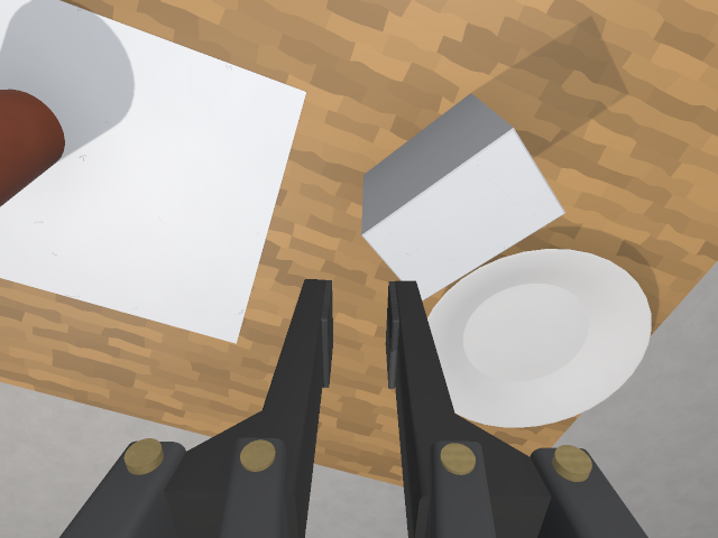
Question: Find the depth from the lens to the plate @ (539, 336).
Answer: approx. 0.378 meters

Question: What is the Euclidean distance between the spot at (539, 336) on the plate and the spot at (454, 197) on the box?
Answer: approx. 0.211 meters

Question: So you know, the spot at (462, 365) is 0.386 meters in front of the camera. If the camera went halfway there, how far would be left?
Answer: 0.193 meters

